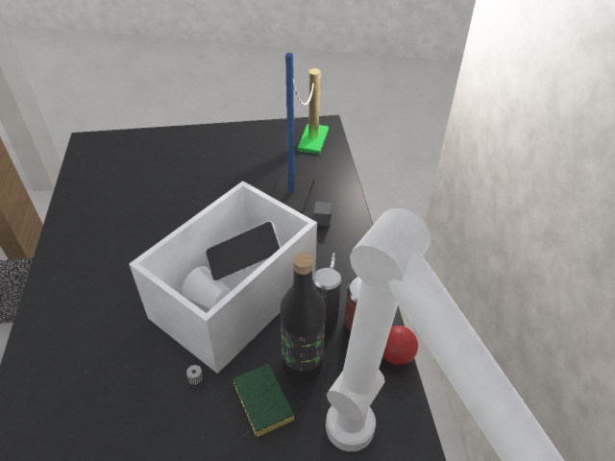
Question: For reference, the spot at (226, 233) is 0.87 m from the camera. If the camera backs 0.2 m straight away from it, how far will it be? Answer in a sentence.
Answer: Going by the figure you gave, it's 1.07 m.

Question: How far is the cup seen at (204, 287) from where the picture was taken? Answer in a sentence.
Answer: The camera is 0.8 m from the cup seen at (204, 287).

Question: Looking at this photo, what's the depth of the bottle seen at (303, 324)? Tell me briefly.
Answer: 0.65 m.

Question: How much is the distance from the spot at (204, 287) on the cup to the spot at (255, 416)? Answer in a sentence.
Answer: I get 0.21 m.

